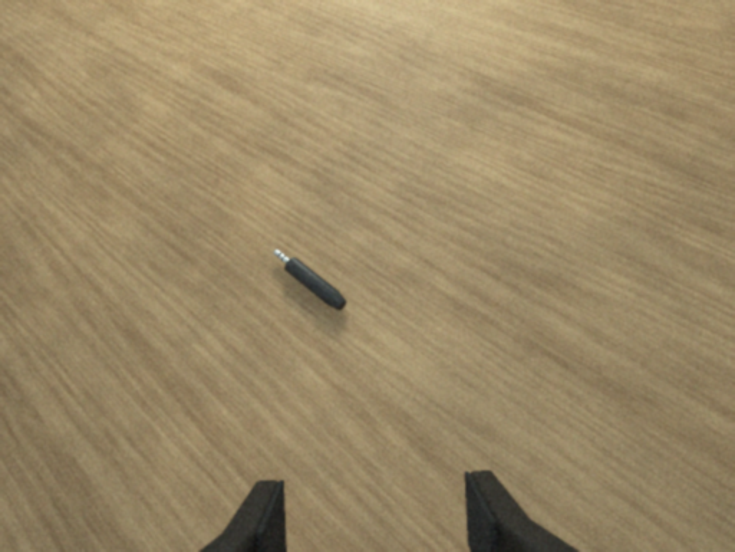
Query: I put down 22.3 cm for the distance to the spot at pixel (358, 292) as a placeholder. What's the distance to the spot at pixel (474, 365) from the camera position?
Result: 22.2 cm
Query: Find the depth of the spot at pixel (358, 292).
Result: 25.1 cm
